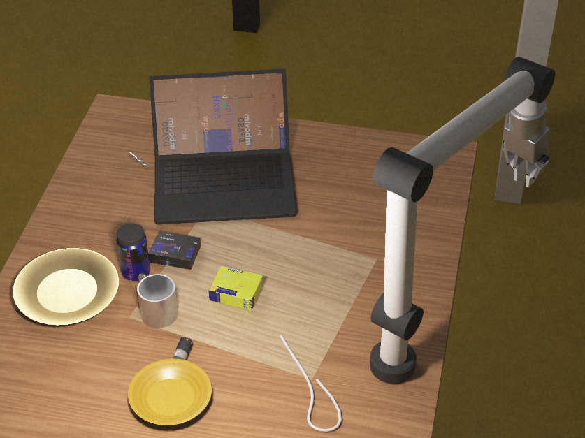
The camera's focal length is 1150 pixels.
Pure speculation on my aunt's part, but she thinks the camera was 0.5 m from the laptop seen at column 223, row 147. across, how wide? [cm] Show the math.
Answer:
Distance ≈ 261.5 cm
Edges: (154, 150), (288, 142)
Size in pixels = √((288 − 154)² + (150 − 142)²) = 134 px
Physical size = distance × size in pixels ÷ focal length = 261.5 × 134 ÷ 1150 = 30.5 cm
